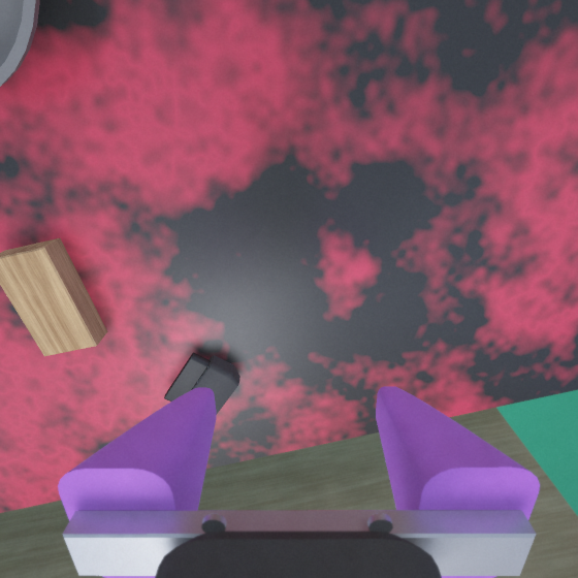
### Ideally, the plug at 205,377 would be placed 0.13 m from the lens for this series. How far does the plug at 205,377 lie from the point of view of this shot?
~0.175 m

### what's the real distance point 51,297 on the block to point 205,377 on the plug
~0.074 m

